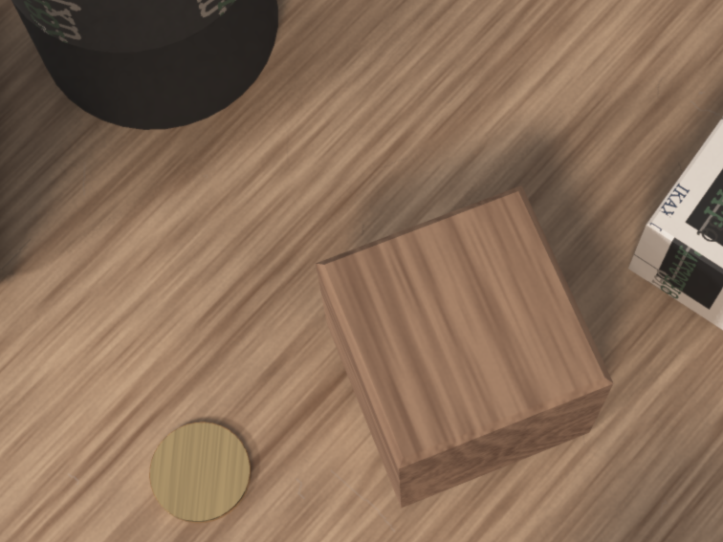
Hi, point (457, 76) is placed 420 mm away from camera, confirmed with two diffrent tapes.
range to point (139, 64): 380 mm.
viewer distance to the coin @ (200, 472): 382 mm.
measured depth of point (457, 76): 420 mm.
